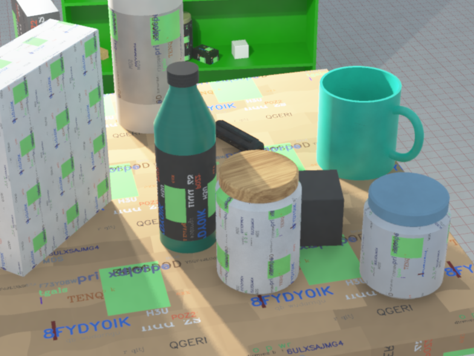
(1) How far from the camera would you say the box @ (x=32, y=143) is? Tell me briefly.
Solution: That's 0.918m.
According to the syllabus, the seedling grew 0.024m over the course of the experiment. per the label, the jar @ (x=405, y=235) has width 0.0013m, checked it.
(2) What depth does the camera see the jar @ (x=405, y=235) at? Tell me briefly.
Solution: That's 0.87m.
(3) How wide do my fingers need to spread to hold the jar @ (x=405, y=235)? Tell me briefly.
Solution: Roughly 0.076m. The 0.0013m figure must have the wrong number or unit.
